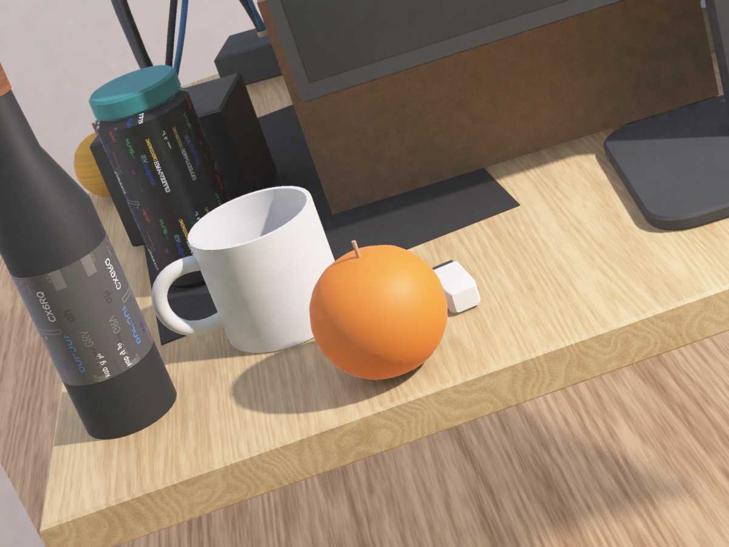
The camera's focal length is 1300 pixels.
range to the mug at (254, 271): 79.1 cm.
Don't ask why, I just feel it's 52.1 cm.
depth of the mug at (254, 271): 79.1 cm.
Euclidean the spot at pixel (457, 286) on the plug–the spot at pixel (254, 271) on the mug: 12.4 cm.
